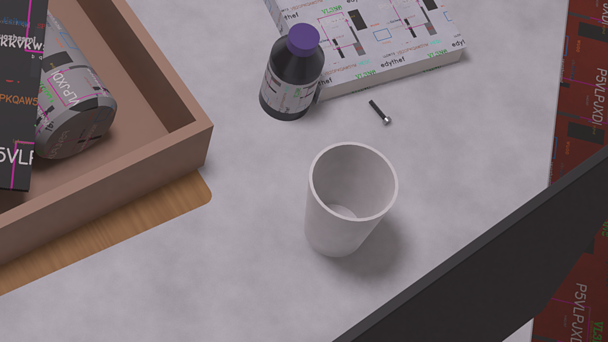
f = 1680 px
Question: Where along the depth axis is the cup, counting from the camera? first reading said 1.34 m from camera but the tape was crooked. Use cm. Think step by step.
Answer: Real size ≈ 7.8 cm
Edges: (309, 170), (376, 224)
Size in the image = √((376 − 309)² + (224 − 170)²) = 86 px
Distance from the camera = focal length × real size / size in the image = 1680 × 7.8 / 86 = 152.4 cm
